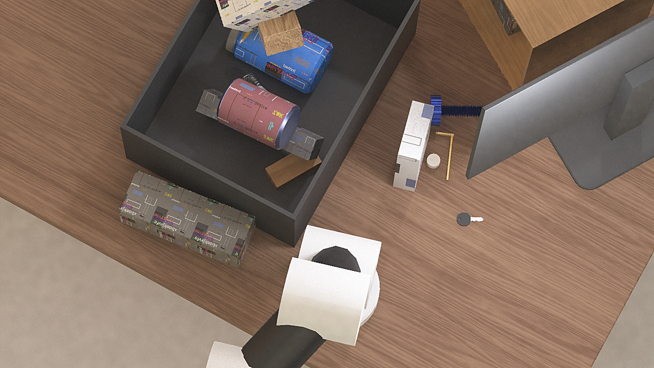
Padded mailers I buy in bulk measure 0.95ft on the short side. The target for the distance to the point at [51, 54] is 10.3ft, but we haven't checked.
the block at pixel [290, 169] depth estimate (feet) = 13.6
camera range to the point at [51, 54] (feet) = 13.8
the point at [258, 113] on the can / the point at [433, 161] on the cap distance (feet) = 1
